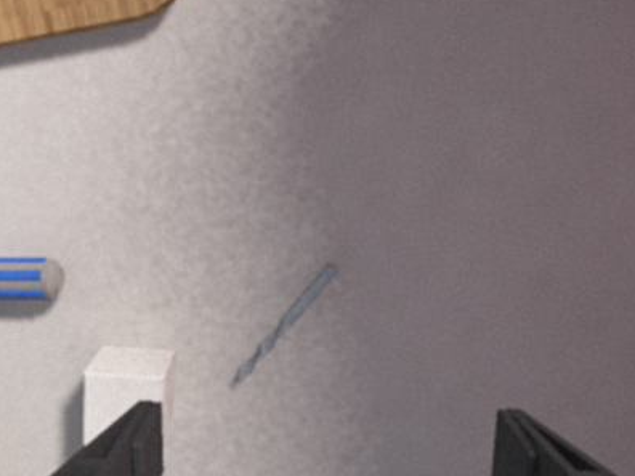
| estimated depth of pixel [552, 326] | 26 cm |
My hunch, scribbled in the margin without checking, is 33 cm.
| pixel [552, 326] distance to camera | 26 cm |
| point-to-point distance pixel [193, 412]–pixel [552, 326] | 15 cm |
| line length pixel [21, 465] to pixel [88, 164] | 13 cm |
